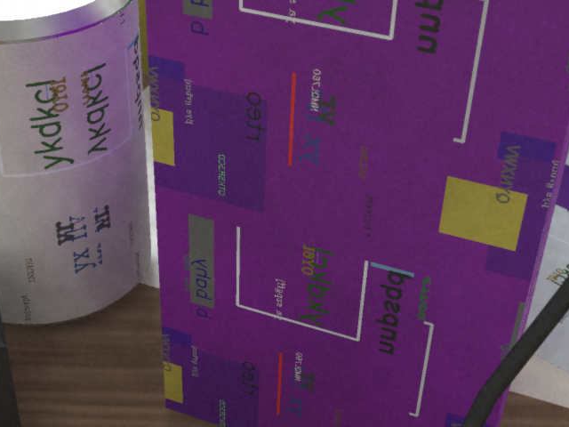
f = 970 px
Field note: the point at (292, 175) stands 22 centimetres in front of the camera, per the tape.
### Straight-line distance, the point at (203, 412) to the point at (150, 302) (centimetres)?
Around 5.6 centimetres.

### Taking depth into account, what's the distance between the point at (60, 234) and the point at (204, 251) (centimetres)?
Around 6.3 centimetres.

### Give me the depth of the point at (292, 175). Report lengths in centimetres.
22 centimetres.

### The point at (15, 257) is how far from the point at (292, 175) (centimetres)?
Around 10.8 centimetres.

